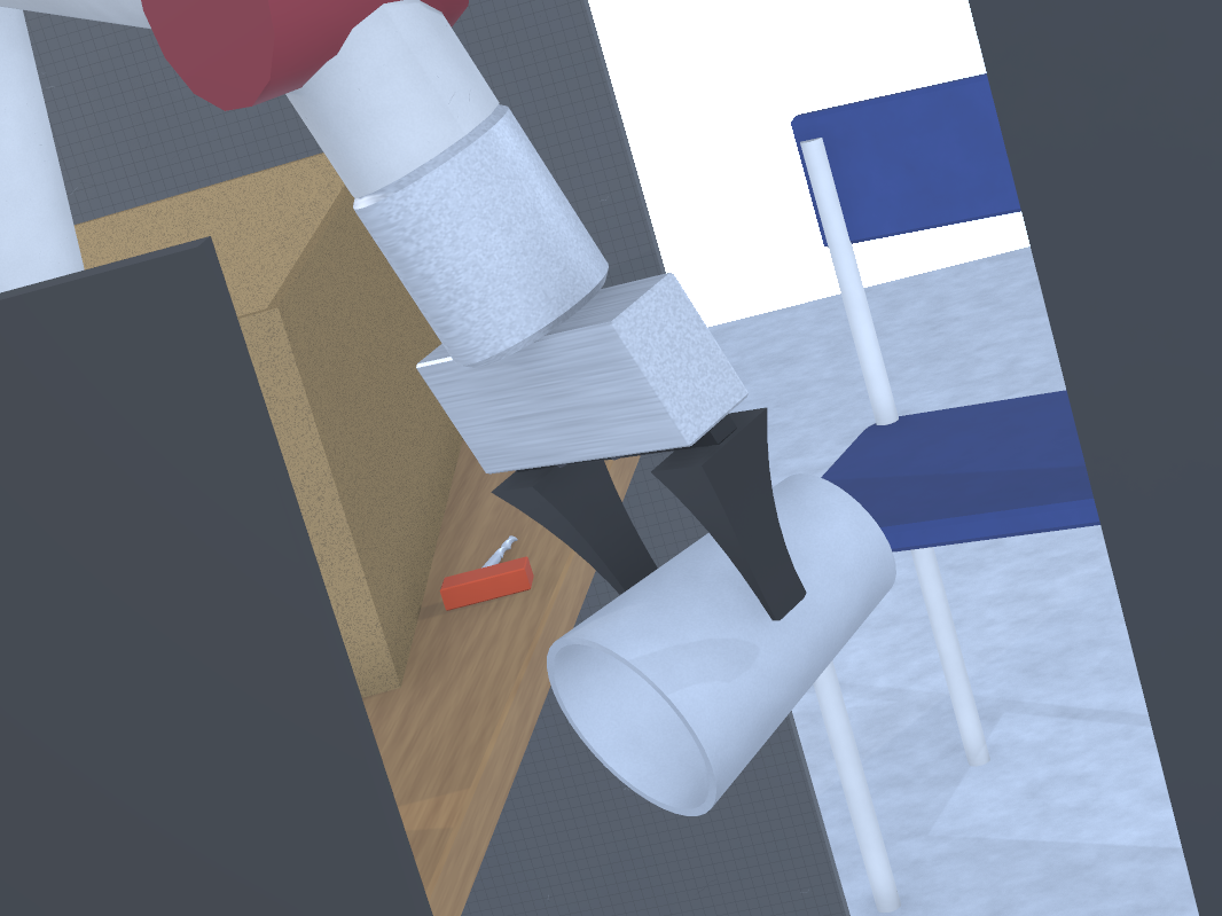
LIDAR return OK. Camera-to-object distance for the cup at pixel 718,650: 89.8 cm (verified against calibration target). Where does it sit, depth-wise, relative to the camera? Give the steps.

Depth: about 89.8 cm (your figure)
Answer: 89.8 cm
